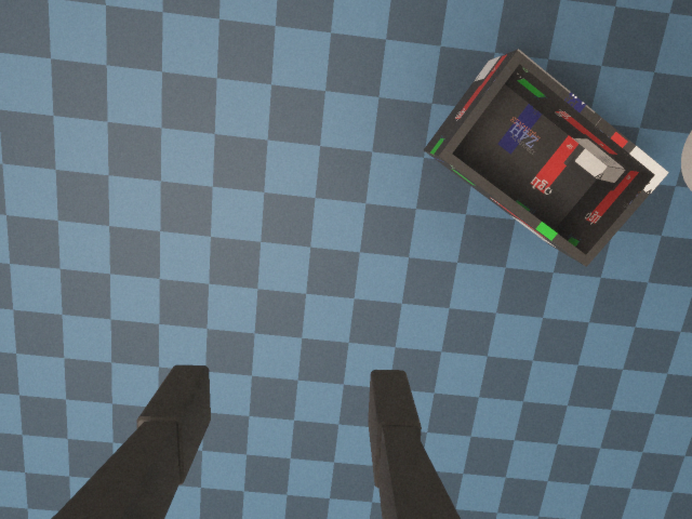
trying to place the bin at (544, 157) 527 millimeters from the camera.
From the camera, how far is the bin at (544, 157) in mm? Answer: approx. 447 millimeters
